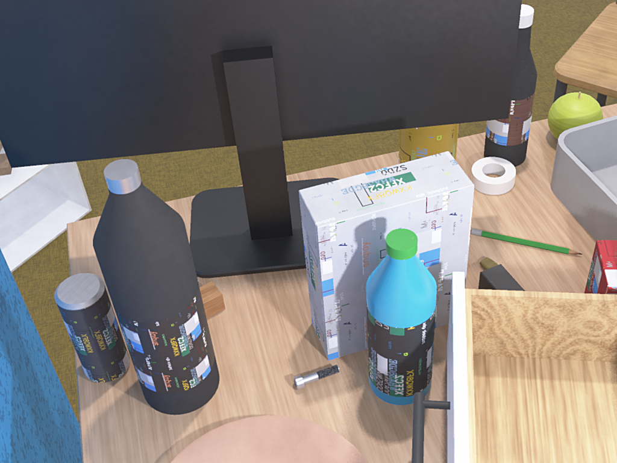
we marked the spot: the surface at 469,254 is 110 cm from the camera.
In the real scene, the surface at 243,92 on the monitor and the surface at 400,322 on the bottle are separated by 33.4 cm, point to point.
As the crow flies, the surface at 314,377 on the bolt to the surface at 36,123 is 45.5 cm.
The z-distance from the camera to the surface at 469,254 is 110 cm.
